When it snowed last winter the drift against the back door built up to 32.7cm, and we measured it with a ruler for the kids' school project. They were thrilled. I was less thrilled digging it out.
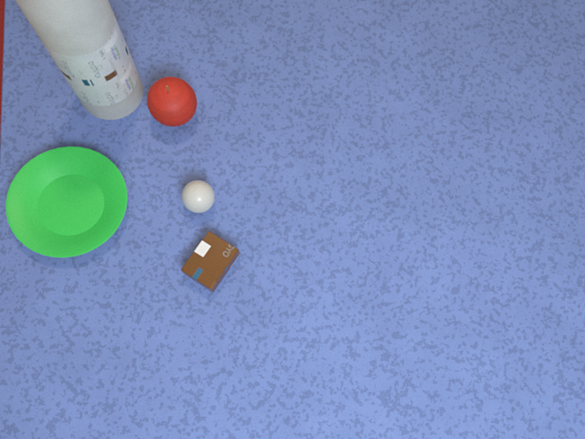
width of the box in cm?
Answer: 5.1
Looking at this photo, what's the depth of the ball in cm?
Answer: 75.1
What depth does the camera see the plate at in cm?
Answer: 77.3
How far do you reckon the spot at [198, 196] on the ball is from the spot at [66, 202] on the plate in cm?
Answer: 18.1
